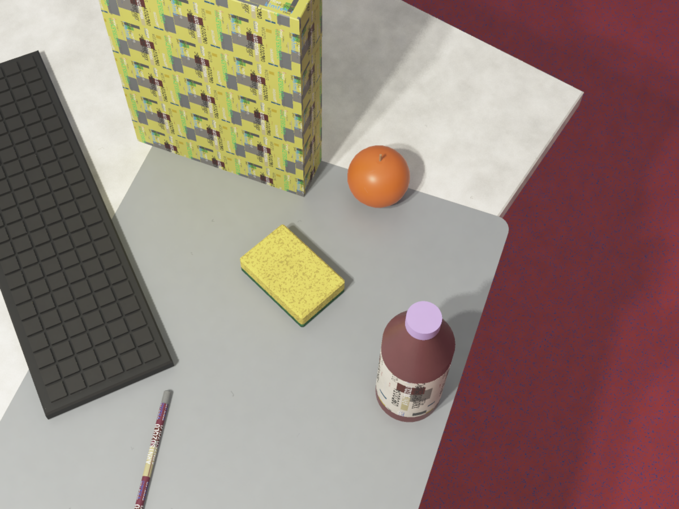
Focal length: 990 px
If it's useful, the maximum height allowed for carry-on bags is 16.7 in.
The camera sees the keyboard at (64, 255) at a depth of 40.4 in.
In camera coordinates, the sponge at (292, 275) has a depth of 39.8 in.
